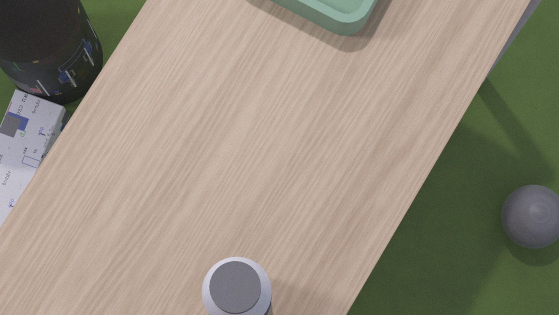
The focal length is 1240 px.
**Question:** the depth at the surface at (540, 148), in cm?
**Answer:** approx. 114.1 centimeters

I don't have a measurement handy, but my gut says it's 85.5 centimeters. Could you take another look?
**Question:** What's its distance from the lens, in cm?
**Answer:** approx. 114.1 centimeters

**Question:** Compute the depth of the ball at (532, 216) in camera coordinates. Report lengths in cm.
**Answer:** approx. 107.3 centimeters

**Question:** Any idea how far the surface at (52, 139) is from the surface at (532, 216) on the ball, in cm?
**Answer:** approx. 42.8 centimeters

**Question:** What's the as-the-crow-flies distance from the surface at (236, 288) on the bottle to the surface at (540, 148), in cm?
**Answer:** approx. 50.6 centimeters

